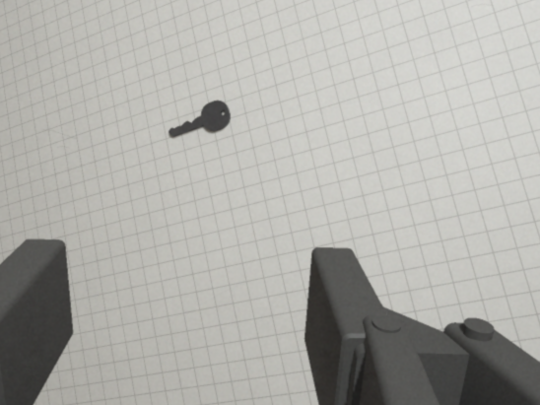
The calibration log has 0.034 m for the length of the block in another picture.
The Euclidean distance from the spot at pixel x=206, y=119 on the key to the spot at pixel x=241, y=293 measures 0.142 m.
